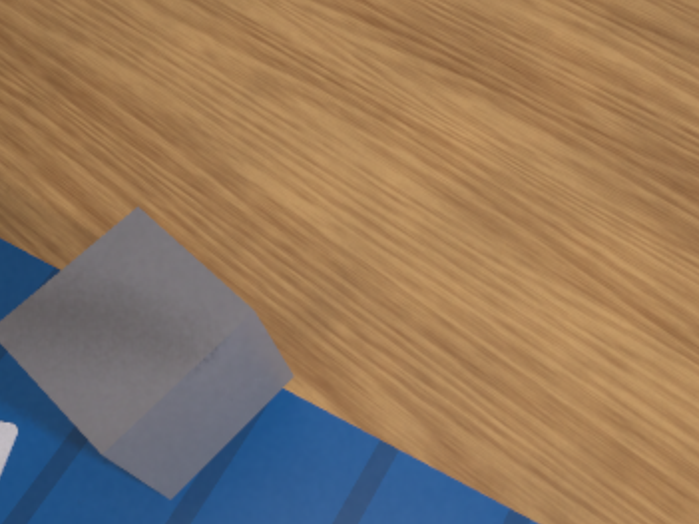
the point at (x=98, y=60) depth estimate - 38cm
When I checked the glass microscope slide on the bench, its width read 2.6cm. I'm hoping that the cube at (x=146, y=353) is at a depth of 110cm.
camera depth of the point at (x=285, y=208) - 33cm
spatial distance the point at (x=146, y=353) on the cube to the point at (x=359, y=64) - 17cm
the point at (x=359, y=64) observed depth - 36cm
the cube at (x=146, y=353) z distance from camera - 25cm
